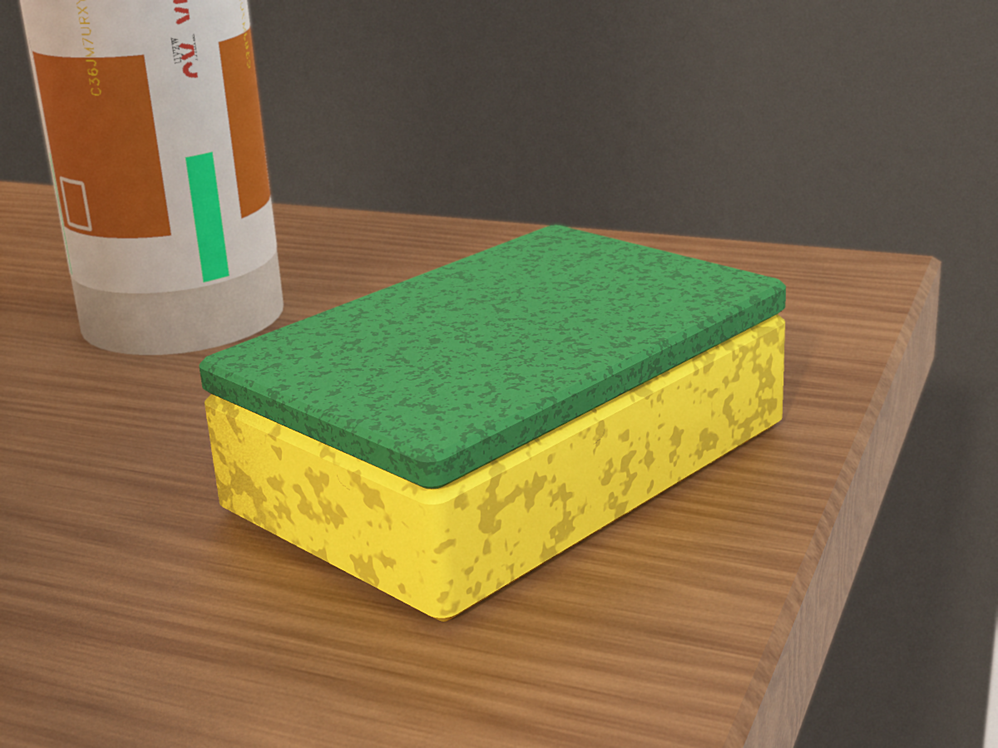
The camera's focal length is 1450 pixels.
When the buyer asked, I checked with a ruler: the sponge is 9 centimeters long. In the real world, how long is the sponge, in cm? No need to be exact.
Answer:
You said it's 9 centimeters.
